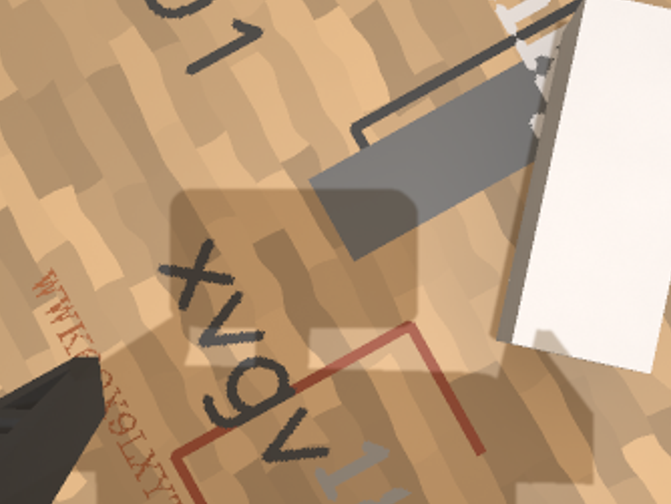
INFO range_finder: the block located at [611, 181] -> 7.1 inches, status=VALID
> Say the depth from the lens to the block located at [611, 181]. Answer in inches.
That's 7.1 inches.
